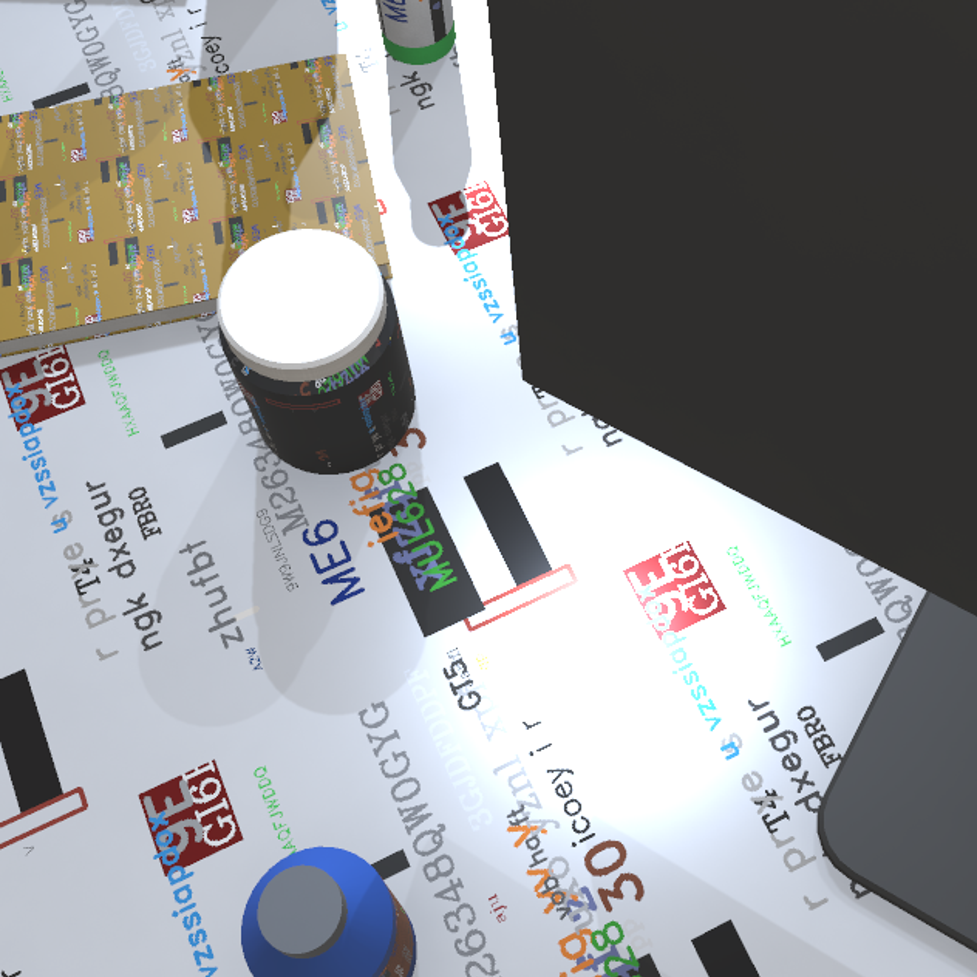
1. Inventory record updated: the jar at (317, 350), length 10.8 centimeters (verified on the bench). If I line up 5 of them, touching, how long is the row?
54 centimeters.
